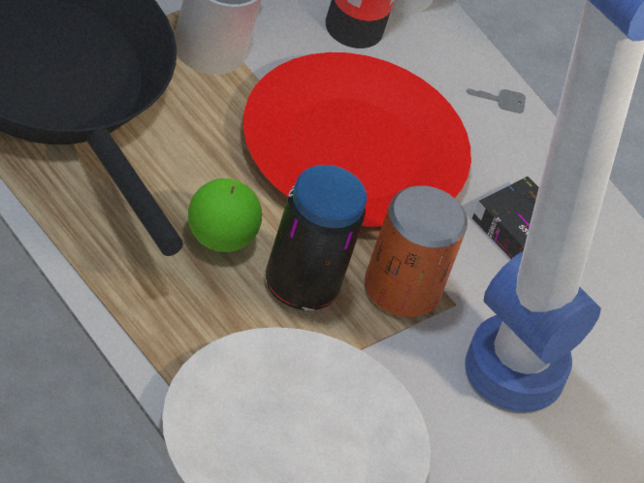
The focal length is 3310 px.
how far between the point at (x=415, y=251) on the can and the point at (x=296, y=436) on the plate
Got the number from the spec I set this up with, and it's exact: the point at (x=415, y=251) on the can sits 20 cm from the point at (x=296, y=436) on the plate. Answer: 20 cm
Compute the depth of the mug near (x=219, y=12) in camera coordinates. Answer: 311 cm
